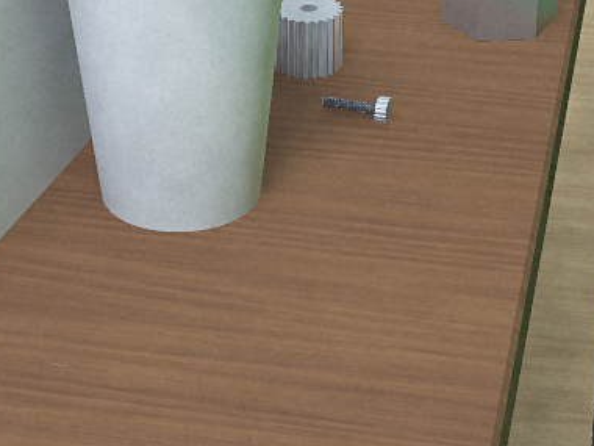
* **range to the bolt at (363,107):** 0.712 meters.
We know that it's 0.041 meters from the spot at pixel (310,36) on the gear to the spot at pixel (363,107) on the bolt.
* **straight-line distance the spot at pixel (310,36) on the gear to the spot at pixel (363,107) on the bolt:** 0.041 meters.
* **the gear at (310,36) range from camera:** 0.751 meters.
